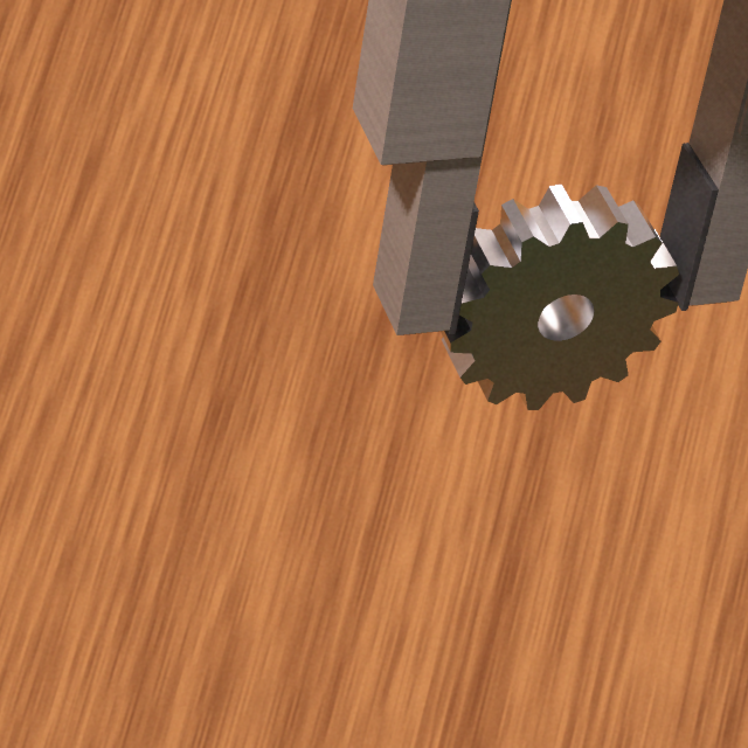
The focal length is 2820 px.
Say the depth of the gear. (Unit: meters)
0.65
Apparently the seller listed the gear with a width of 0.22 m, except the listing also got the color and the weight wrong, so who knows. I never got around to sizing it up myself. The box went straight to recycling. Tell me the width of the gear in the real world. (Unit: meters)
0.055
